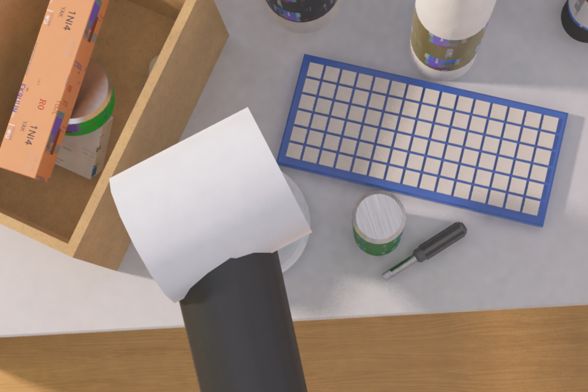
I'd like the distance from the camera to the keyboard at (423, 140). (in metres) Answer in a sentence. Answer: The camera sees the keyboard at (423, 140) at a depth of 1.092 m.
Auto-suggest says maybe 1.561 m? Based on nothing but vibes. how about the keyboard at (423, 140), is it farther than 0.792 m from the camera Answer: yes
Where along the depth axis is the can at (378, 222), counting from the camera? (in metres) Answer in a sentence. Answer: The can at (378, 222) has a depth from the camera of 0.965 m.
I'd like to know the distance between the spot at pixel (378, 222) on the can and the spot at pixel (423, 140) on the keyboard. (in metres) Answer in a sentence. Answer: The Euclidean distance from the spot at pixel (378, 222) on the can to the spot at pixel (423, 140) on the keyboard measures 0.166 m.
